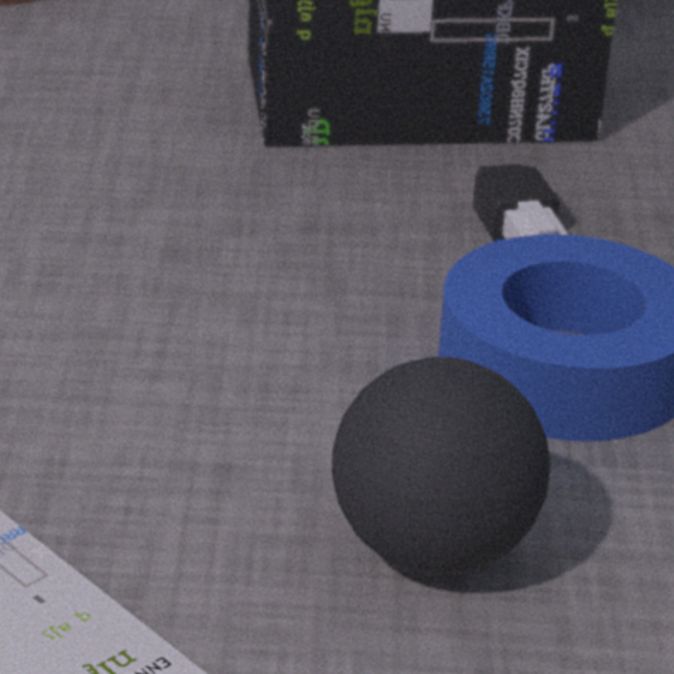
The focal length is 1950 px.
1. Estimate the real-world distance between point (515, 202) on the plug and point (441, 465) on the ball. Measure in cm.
14.9cm
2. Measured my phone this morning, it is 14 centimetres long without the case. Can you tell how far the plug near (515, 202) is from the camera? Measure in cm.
49.6cm
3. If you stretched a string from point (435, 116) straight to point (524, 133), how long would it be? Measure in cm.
2.6cm
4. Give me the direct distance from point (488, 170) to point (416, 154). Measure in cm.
3.7cm
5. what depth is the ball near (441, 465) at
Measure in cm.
36.1cm
